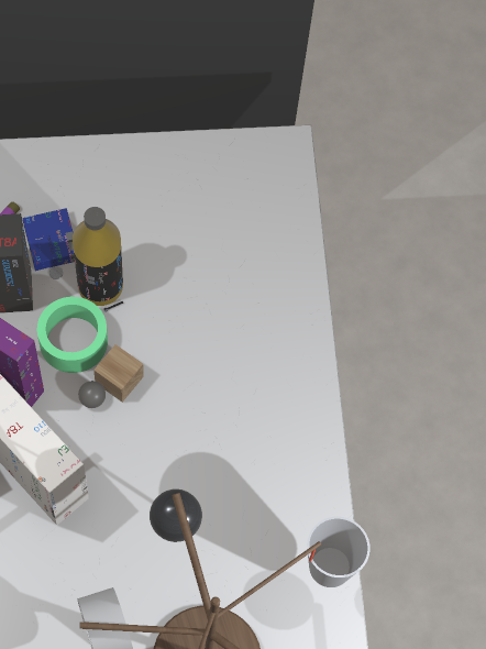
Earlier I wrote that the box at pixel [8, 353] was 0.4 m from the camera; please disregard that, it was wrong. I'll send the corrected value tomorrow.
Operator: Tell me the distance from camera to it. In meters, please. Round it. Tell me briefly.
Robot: The box at pixel [8, 353] sits 2 m from the camera.
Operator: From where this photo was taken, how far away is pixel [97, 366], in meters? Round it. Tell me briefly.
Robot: The range from the camera to pixel [97, 366] is 2.2 m.
